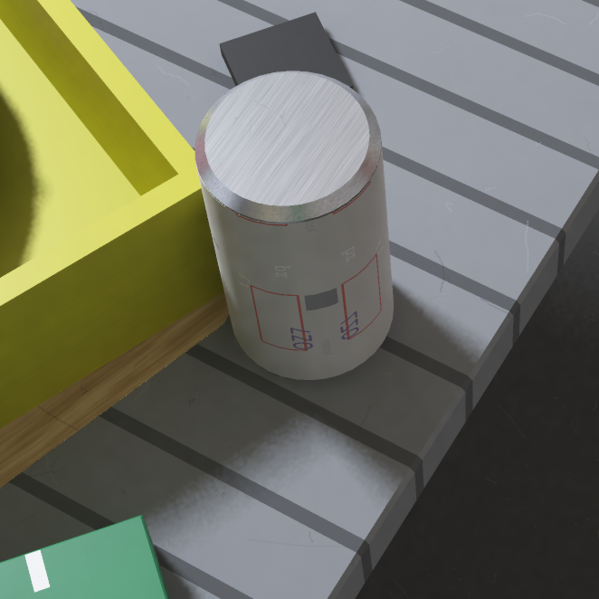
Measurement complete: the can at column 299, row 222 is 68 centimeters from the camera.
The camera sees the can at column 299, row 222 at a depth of 68 centimeters.
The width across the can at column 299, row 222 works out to 7 centimeters.
